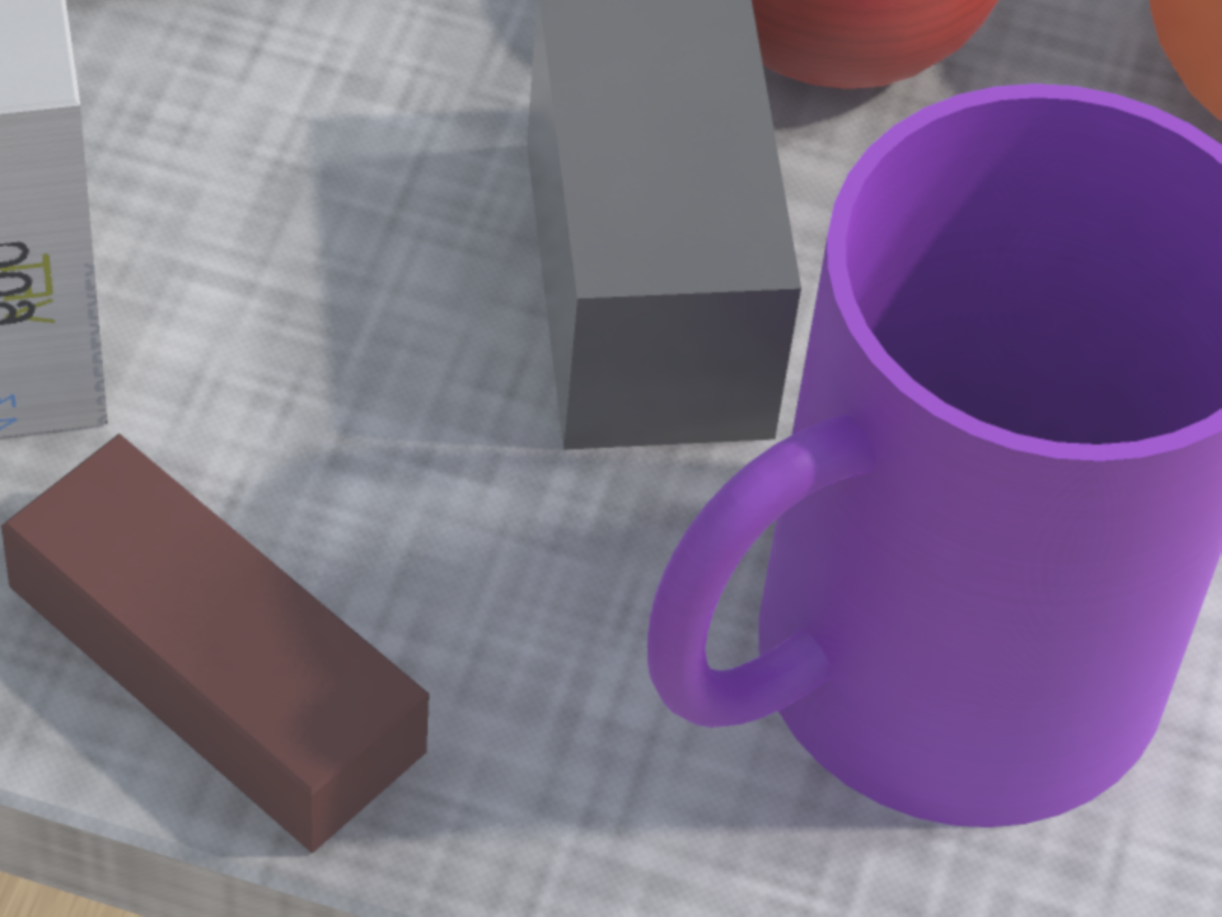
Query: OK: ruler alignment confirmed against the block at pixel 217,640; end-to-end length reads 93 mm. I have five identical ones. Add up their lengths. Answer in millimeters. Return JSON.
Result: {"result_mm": 465}
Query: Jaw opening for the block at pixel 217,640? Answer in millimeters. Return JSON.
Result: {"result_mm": 39}
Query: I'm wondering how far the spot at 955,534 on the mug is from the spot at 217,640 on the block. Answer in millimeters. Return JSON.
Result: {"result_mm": 156}
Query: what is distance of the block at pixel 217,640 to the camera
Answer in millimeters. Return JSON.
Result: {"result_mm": 701}
